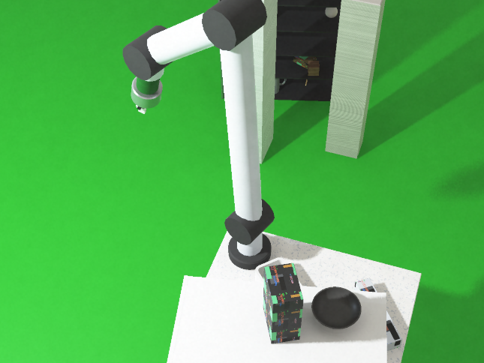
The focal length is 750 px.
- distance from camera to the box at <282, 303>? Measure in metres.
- It's about 1.55 m away.
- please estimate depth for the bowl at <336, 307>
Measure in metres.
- The bowl at <336, 307> sits about 1.73 m away.
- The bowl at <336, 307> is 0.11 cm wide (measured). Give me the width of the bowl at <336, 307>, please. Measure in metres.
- I think there's been a mix-up: it looks like 0.11 m, not 0.11 cm.
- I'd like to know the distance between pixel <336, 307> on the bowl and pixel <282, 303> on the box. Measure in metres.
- Just about 0.22 m.
